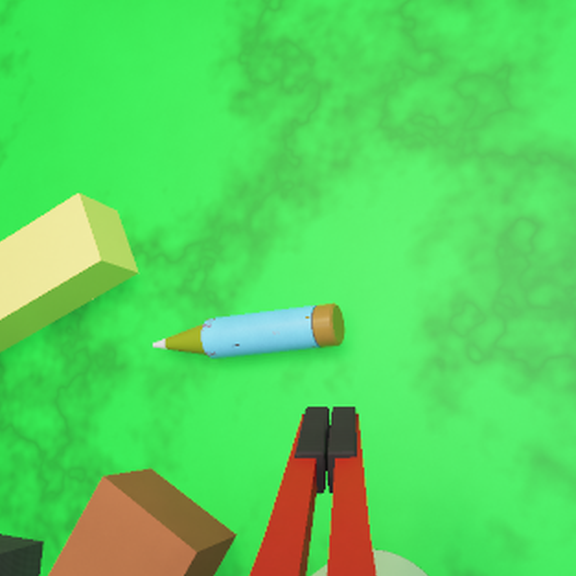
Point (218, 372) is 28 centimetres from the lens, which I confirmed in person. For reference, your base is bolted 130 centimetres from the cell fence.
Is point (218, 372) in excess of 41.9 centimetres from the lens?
no
